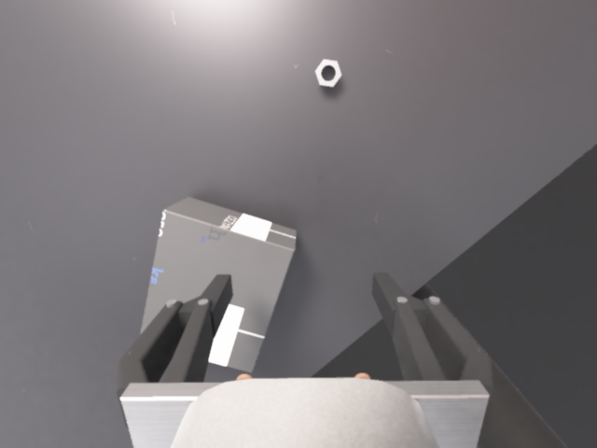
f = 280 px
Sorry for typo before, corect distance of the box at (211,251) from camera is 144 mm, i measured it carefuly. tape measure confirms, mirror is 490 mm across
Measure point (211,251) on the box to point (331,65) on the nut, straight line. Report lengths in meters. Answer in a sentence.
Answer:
It comes to 0.113m.
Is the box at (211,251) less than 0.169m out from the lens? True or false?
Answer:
true
